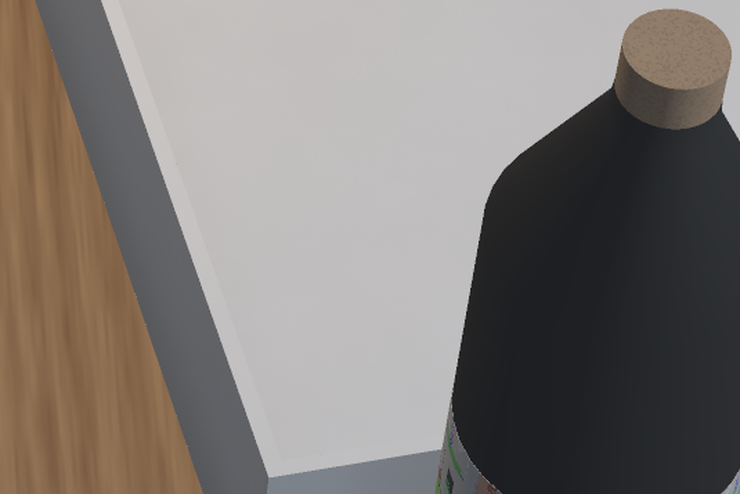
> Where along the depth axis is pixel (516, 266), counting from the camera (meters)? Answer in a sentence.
The depth at pixel (516, 266) is 1.5 meters.
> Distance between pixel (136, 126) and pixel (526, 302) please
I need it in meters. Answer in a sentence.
A string stretched from pixel (136, 126) to pixel (526, 302) would measure 0.3 meters.
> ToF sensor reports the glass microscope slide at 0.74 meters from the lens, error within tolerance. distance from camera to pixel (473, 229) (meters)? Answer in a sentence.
Relative to the camera, pixel (473, 229) sits at a depth of 1.9 meters.
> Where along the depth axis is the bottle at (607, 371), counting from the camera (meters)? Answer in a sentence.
The z-distance from the camera to the bottle at (607, 371) is 1.5 meters.
